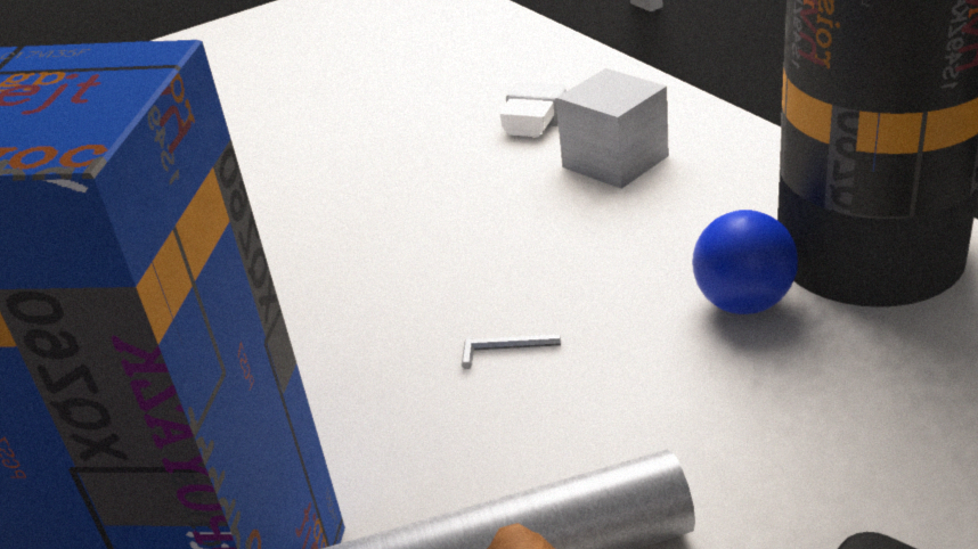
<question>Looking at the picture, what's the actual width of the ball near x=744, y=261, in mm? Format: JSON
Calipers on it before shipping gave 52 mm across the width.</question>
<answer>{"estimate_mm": 52}</answer>
